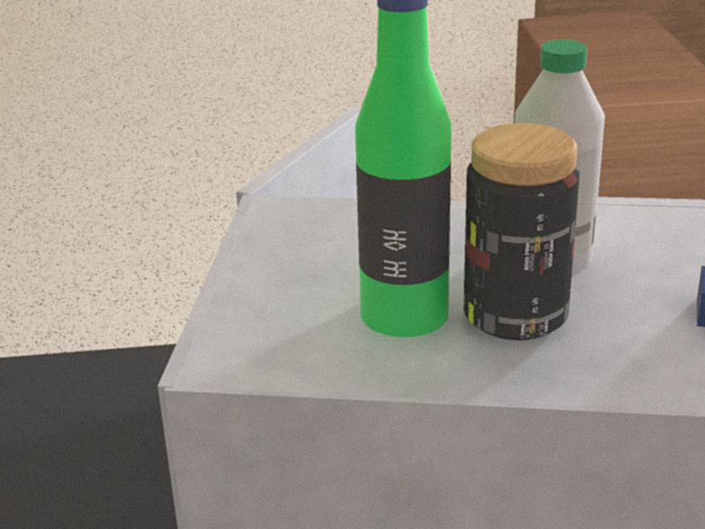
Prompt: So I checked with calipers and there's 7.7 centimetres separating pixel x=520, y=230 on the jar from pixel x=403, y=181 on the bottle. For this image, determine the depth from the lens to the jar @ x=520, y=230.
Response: About 69.4 centimetres

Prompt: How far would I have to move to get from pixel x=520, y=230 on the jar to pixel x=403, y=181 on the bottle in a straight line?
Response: 7.7 centimetres

